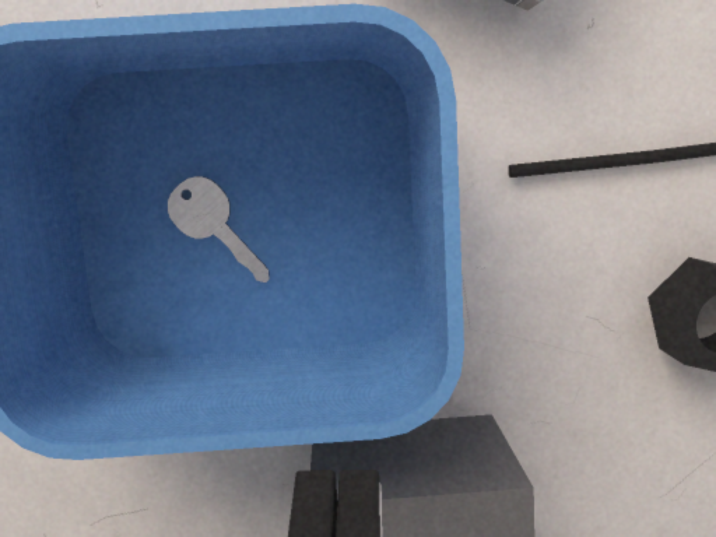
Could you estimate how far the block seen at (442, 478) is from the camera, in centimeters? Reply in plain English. The block seen at (442, 478) has a depth from the camera of 22.6 cm.
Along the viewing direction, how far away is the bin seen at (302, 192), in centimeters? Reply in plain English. The depth of the bin seen at (302, 192) is 25.2 cm.
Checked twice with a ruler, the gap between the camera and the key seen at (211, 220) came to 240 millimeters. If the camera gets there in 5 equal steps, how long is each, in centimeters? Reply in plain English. It works out to 4.8 cm.
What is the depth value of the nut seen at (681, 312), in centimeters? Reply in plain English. The range from the camera to the nut seen at (681, 312) is 23.7 cm.
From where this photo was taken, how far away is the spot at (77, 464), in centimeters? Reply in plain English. The camera is separated from the spot at (77, 464) by 26.2 cm.
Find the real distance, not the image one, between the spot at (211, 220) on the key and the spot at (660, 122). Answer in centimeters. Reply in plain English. A string stretched from the spot at (211, 220) on the key to the spot at (660, 122) would measure 16.6 cm.
